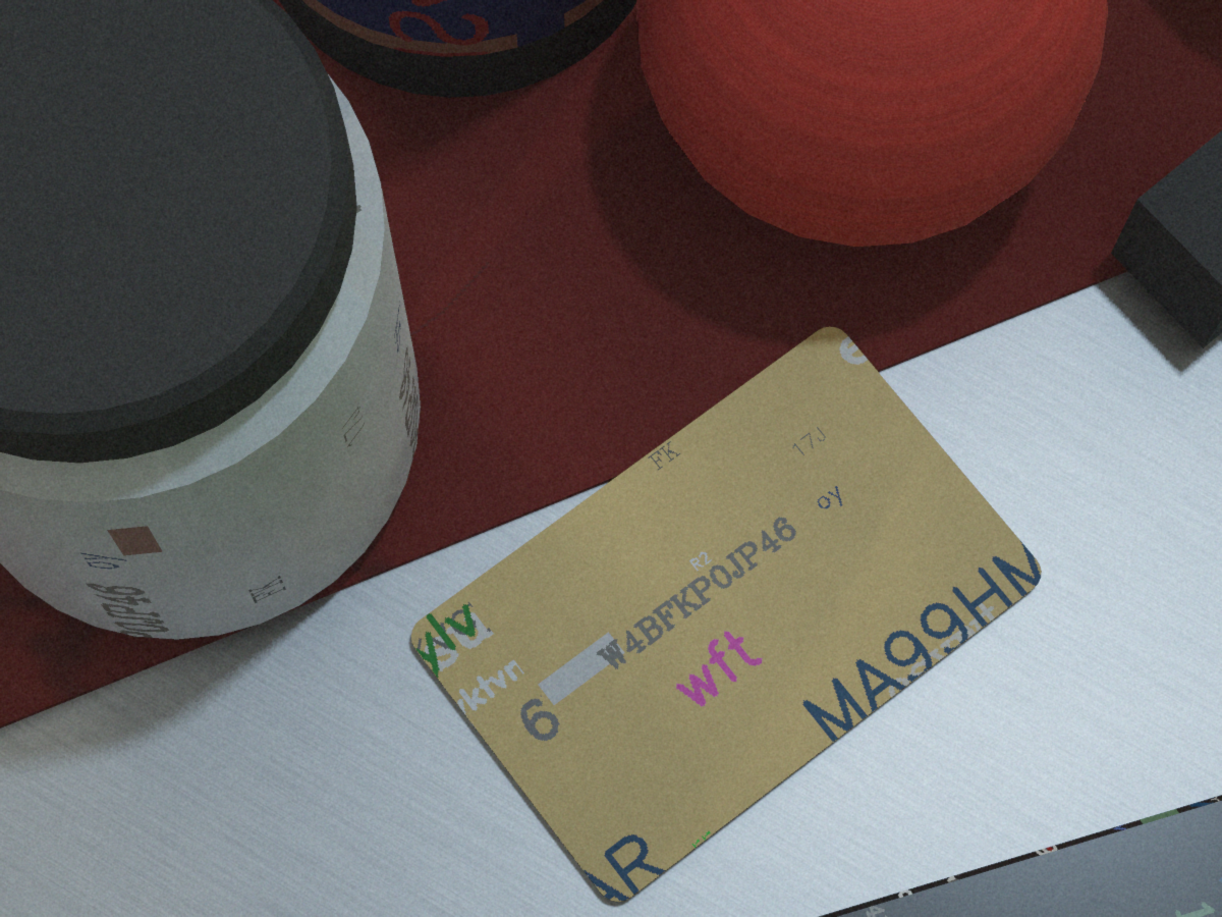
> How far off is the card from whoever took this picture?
About 39.8 cm.
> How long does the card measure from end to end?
About 8.6 cm.
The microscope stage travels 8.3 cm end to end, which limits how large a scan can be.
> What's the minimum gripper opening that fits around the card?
About 5.4 cm.
